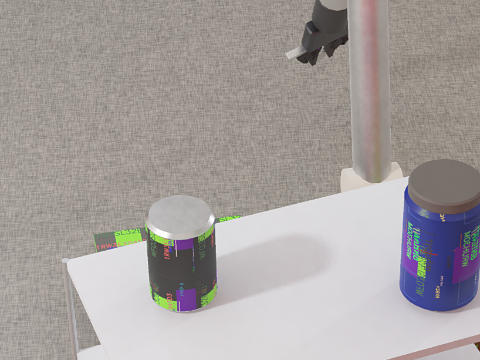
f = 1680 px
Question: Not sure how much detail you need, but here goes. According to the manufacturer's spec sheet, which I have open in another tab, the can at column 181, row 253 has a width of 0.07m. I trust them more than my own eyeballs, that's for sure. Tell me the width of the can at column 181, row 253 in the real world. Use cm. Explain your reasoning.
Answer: True size ~ 7.0 cm (as stated)
Answer: 7.0 cm
